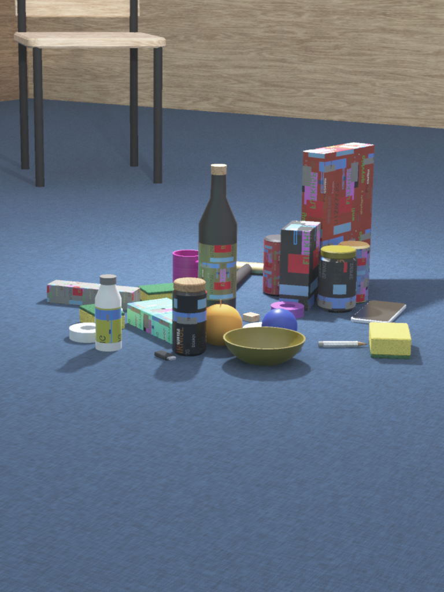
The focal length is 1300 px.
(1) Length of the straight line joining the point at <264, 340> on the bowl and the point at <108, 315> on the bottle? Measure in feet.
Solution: 0.9 ft
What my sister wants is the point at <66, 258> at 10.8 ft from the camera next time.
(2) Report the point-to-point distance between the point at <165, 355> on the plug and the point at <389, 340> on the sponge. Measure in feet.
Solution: 1.3 ft
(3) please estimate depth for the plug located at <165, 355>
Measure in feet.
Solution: 7.5 ft
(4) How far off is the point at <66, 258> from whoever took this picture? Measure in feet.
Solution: 10.1 ft
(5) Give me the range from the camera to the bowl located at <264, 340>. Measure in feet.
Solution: 7.7 ft
